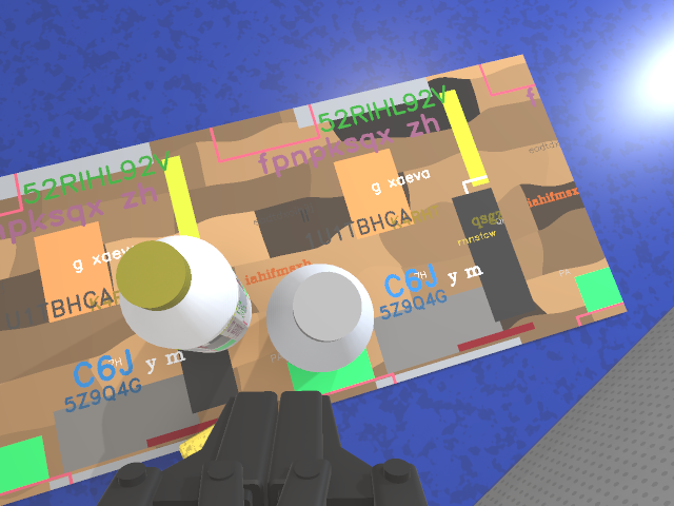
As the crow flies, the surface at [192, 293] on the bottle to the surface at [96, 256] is 19 cm.
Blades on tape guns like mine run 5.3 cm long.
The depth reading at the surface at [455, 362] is 39.5 cm.
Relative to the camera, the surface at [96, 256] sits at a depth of 38.8 cm.
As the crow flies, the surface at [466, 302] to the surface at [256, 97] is 24.5 cm.
